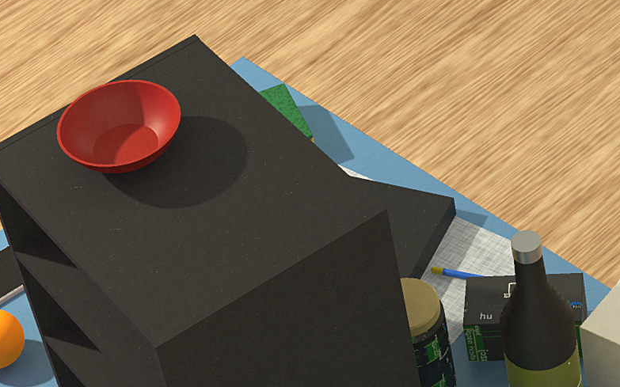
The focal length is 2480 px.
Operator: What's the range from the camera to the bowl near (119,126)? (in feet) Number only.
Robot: 8.1
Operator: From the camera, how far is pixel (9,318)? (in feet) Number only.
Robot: 9.2
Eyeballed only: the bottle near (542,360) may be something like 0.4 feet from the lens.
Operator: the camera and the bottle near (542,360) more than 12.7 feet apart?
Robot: No
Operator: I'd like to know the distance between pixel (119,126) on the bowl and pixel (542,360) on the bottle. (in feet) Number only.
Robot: 1.6
